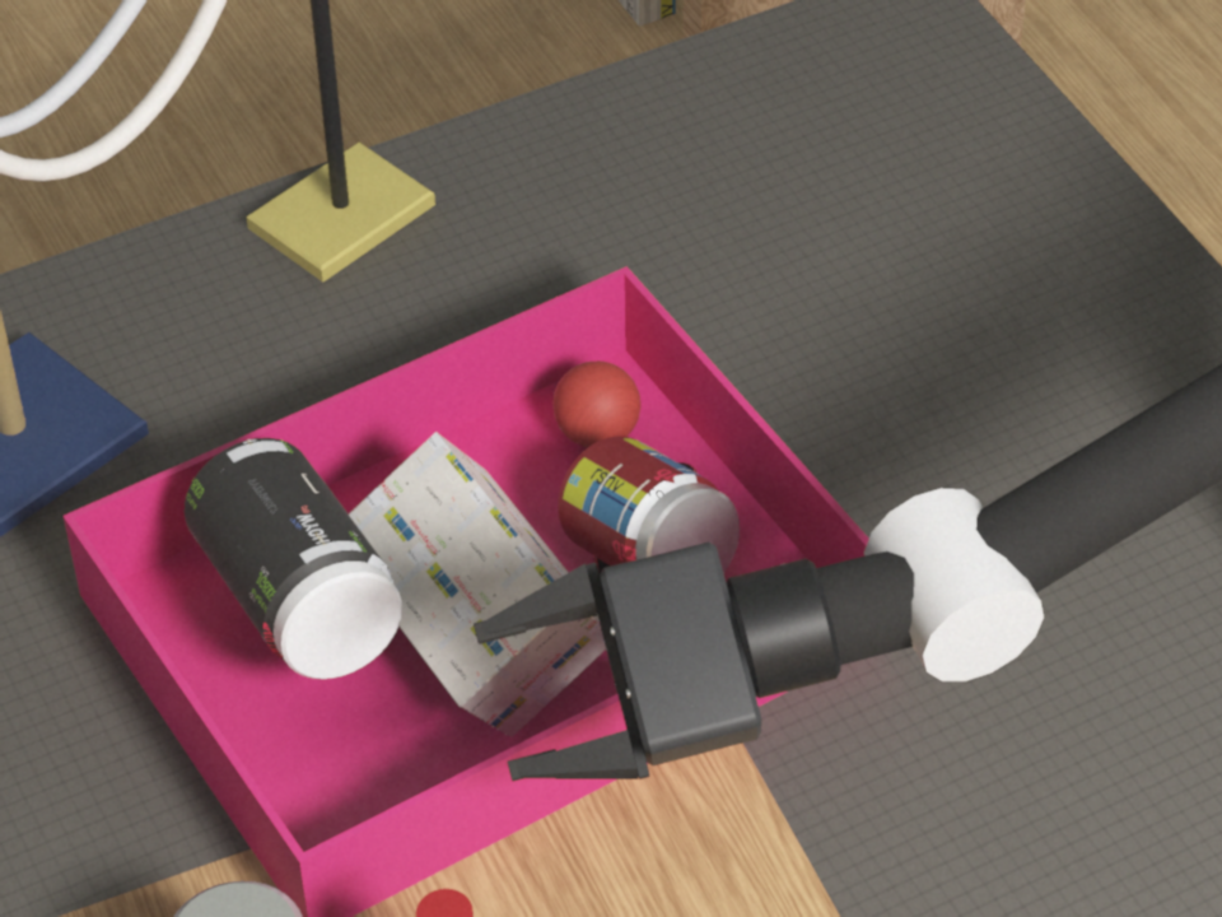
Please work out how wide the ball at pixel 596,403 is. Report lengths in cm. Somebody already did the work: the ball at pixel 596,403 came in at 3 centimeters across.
3 centimeters

